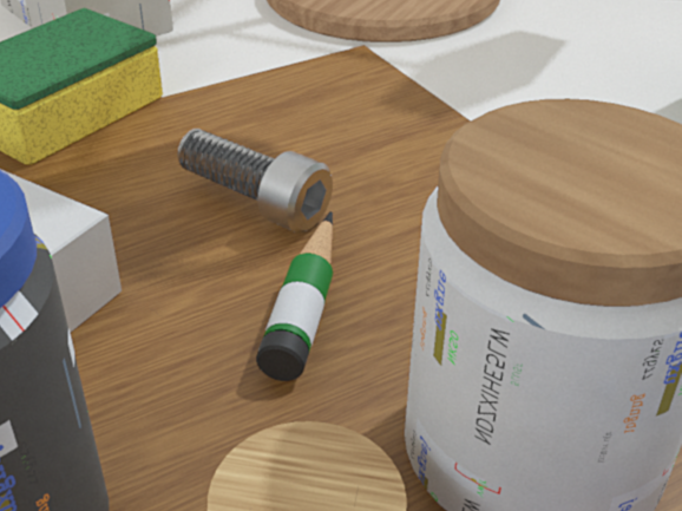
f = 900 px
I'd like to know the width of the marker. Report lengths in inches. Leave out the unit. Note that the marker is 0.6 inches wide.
0.6
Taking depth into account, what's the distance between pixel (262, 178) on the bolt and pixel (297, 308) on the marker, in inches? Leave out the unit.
2.9
